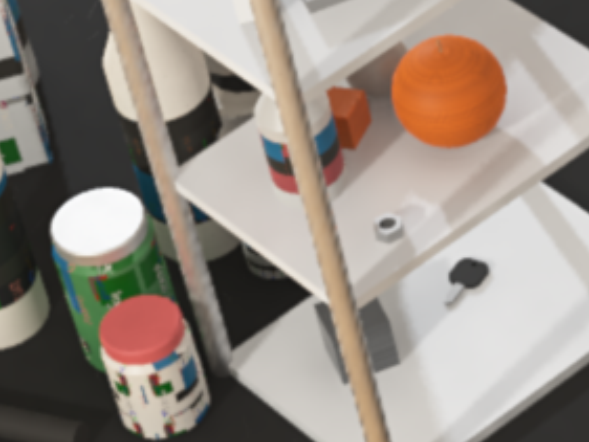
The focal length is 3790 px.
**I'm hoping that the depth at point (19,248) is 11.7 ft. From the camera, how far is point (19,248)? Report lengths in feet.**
around 9.6 ft

